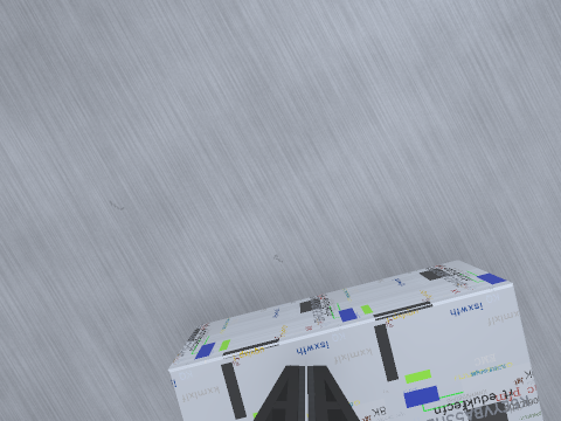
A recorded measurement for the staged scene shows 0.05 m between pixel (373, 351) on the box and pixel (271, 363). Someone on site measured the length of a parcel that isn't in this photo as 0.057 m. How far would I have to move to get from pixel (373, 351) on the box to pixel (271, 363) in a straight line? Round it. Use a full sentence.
Measured point to point, pixel (373, 351) on the box and pixel (271, 363) are 0.05 m apart.
